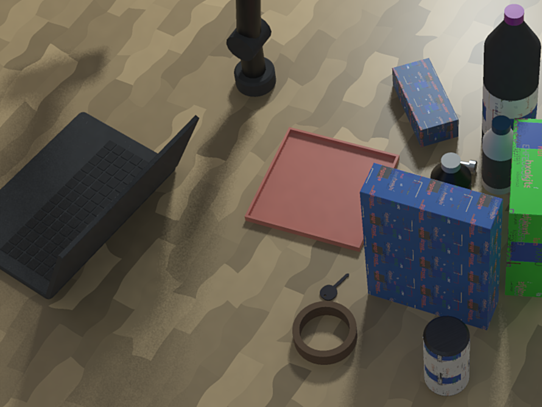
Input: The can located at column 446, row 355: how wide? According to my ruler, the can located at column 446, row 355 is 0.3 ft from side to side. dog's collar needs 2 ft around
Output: 0.3 ft
